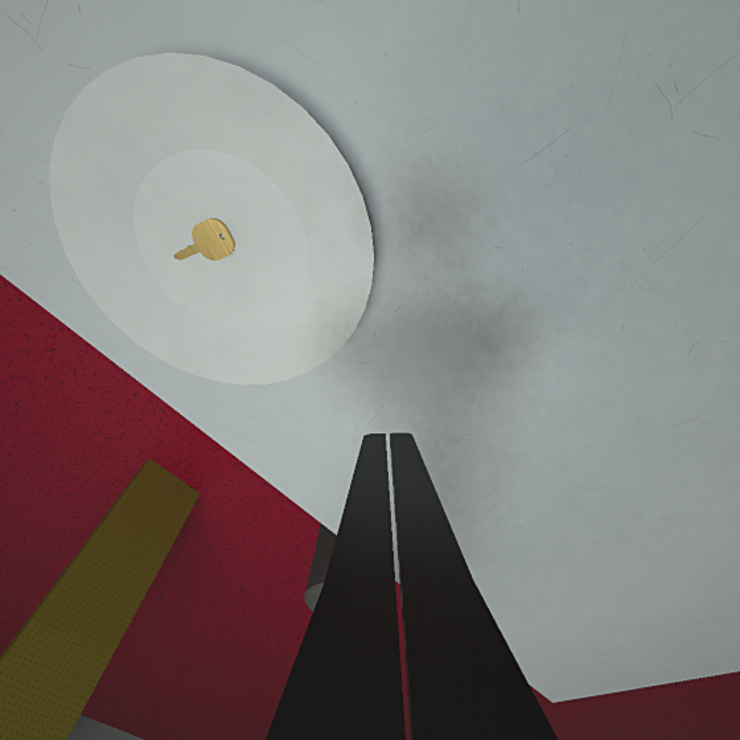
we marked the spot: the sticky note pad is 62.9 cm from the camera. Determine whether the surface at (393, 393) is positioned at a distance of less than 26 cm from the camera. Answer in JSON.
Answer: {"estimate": false}
